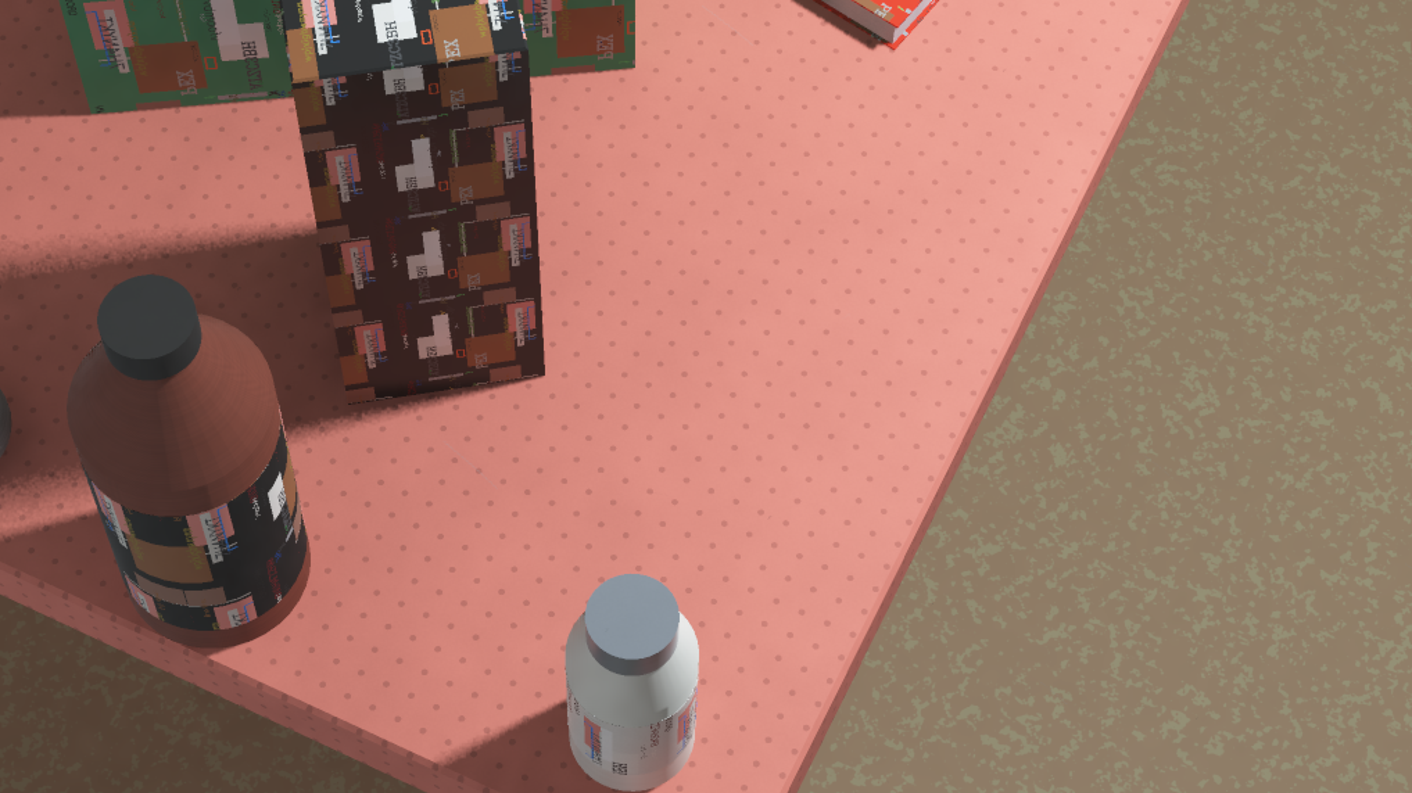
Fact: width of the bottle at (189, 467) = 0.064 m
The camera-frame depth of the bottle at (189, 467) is 0.896 m.
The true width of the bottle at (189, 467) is 0.064 m.
